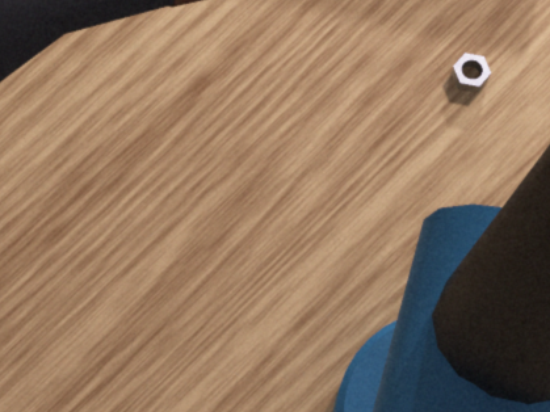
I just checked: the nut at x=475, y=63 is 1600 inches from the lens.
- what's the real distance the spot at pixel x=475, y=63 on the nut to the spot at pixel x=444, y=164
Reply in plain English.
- Looks like 2.6 inches.
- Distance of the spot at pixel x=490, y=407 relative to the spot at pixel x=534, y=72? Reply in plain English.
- About 13.8 inches.
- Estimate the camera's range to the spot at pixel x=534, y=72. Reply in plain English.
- Approximately 45.7 inches.
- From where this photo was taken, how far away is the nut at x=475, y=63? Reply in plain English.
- I think there's been a mix-up: it looks like 45.4 inches, not 1600 inches.
